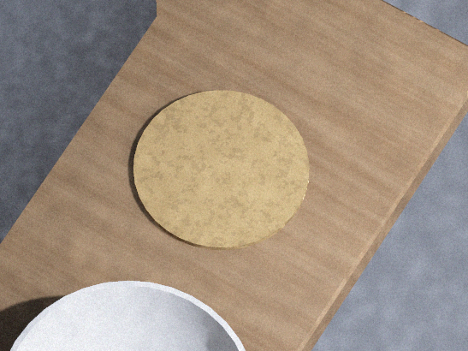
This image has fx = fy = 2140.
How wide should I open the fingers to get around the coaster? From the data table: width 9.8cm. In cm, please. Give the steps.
True size = 9.8 cm (from the question)
Answer: 9.8 cm
